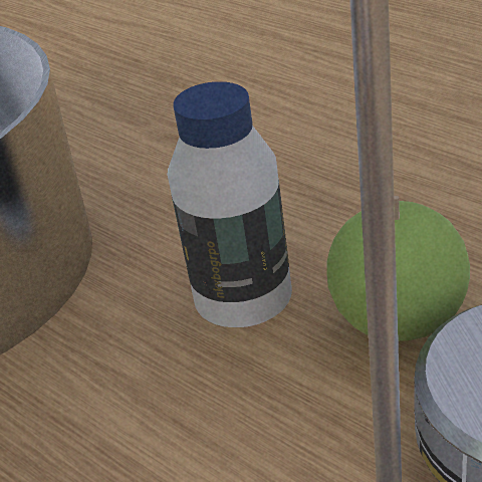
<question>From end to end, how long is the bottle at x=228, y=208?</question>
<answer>0.108 meters</answer>
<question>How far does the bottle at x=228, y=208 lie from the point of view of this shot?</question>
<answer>0.362 meters</answer>
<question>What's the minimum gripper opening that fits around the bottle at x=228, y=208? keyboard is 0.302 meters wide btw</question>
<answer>0.044 meters</answer>
